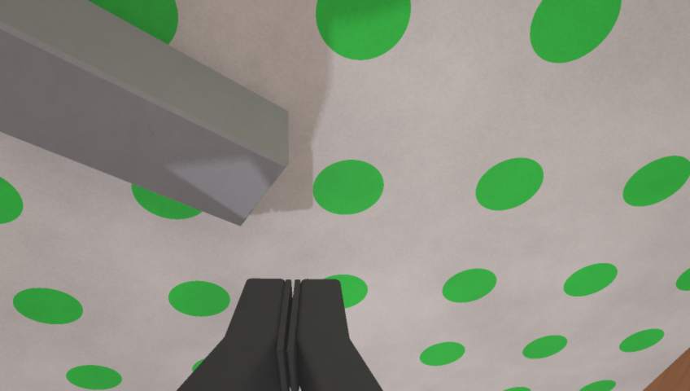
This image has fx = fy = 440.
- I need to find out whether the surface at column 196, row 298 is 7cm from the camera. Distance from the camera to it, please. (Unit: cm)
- 14.6cm
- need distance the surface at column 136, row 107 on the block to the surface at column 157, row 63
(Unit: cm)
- 1.2cm
